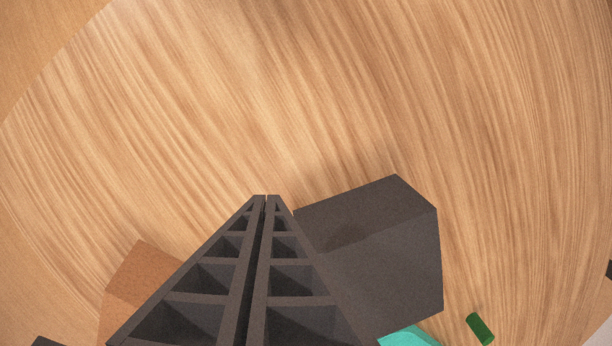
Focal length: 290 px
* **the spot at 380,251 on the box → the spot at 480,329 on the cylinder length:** 28.4 centimeters.
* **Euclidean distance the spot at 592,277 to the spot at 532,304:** 26 centimeters.
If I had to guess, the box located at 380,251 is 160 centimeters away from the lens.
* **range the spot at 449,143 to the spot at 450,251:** 13 centimeters.
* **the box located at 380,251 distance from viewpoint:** 19.1 centimeters.
